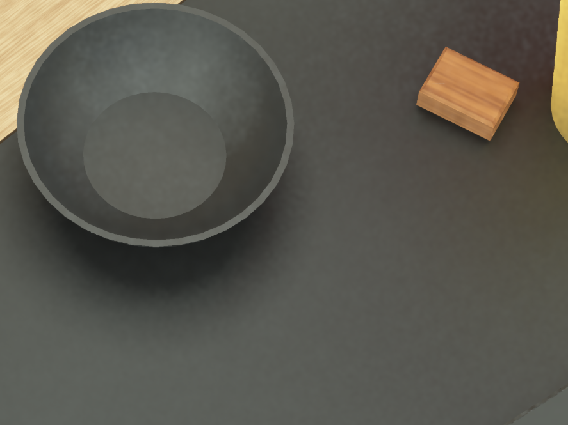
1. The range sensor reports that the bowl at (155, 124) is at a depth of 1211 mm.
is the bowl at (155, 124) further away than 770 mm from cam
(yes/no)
Yes.
